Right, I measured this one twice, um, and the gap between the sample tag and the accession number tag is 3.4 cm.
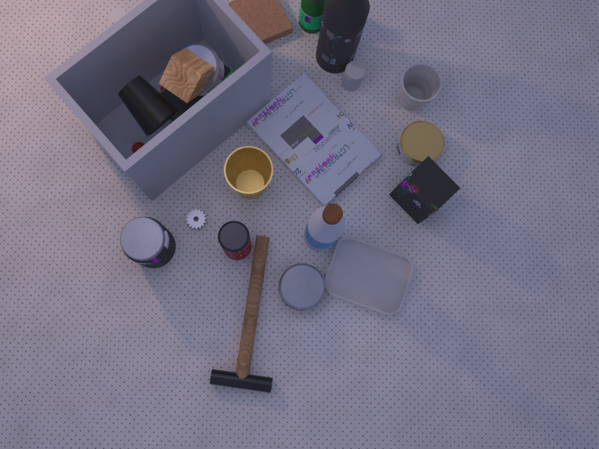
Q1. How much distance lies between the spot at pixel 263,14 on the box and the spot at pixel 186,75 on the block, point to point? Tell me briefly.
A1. About 30.3 cm, straight-line.

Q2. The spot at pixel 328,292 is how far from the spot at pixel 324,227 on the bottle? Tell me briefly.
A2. 20 cm

